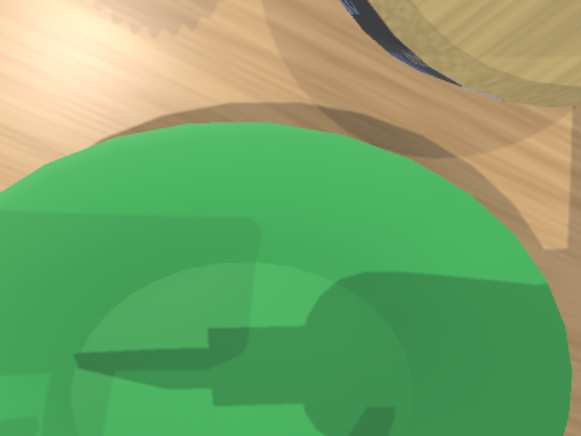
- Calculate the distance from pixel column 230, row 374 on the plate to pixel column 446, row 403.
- roughly 0.061 meters
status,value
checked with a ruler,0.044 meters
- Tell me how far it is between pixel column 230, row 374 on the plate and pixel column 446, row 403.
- 0.044 meters
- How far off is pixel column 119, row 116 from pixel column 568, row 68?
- roughly 0.063 meters
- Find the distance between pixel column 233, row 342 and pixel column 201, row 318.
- roughly 0.008 meters
